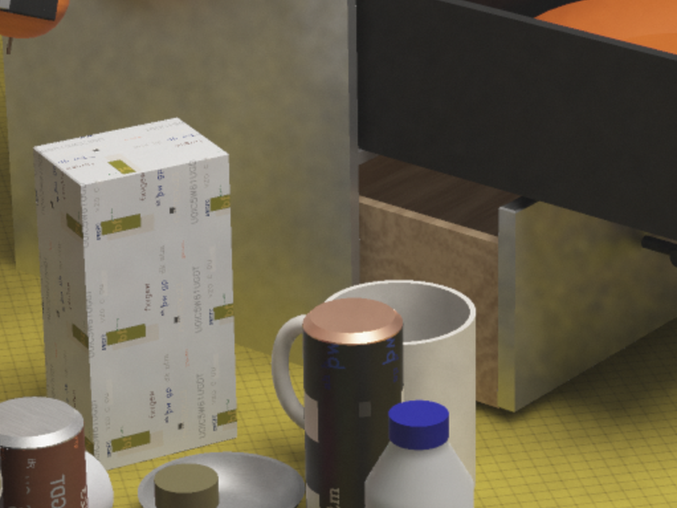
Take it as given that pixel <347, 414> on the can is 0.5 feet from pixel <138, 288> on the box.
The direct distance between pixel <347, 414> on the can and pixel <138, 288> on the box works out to 0.5 feet.
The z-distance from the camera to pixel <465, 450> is 5.5 feet.
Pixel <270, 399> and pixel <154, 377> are 0.3 feet apart.
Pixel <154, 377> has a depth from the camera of 5.7 feet.
